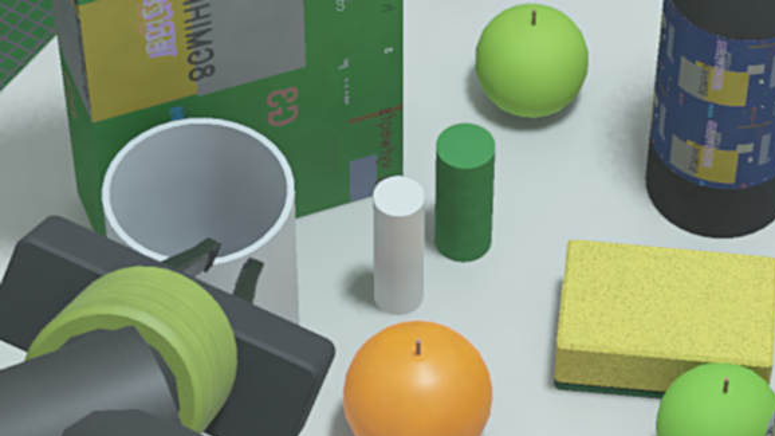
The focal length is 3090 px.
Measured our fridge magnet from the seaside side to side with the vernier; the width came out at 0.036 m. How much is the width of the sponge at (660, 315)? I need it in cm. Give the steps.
Distance from the camera: about 151.3 cm
Edges: (559, 314), (774, 333)
Size in pixels = sqrt((774 - 559)^2 + (333 - 314)^2) = 216 px
Physical size = distance from the camera * size in pixels / focal length = 151.3 * 216 / 3090 = 10.6 cm
